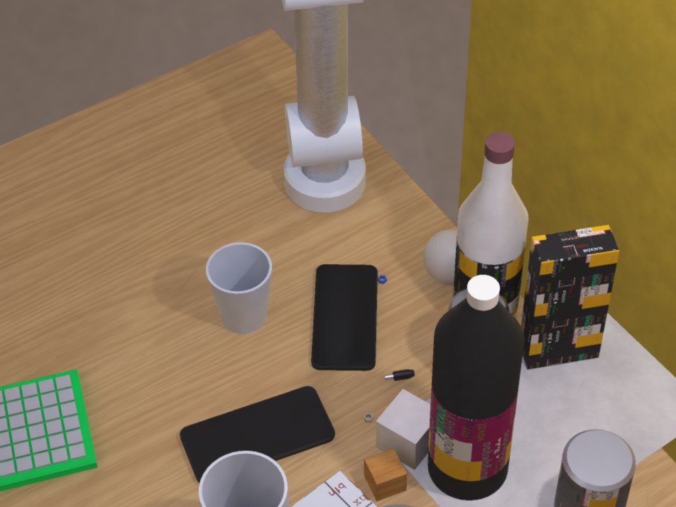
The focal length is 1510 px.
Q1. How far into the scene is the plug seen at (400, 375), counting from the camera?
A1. 1.71 meters.

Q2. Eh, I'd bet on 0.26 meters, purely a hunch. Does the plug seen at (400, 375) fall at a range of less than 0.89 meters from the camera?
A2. Nope.

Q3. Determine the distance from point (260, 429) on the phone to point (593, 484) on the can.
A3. 0.38 meters.

